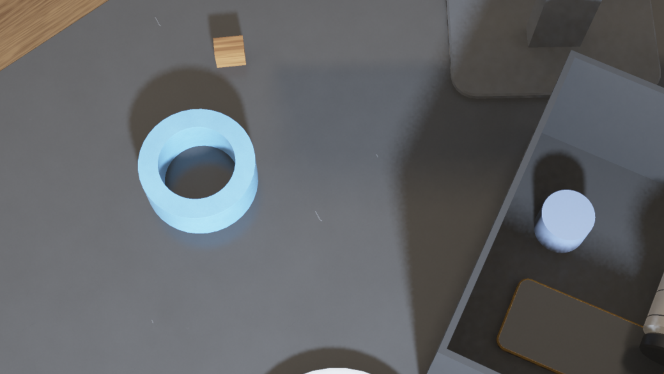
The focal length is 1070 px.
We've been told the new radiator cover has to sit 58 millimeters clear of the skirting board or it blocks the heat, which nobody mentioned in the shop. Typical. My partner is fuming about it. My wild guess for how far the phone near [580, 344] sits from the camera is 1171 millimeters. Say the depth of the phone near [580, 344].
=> About 1025 millimeters.
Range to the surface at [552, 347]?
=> About 1024 millimeters.
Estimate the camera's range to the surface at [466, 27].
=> About 1144 millimeters.
